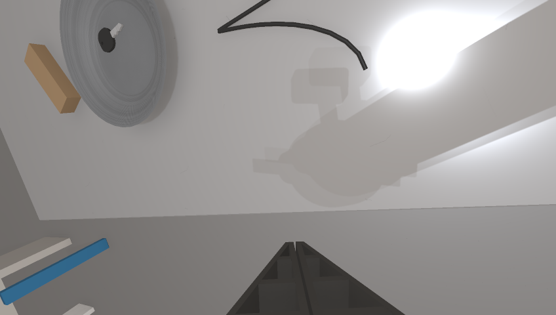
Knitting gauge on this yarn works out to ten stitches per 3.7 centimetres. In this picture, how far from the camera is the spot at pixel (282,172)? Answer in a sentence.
It's about 26.5 centimetres away.
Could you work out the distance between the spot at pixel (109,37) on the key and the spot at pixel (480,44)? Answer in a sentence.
I get 39.1 centimetres.
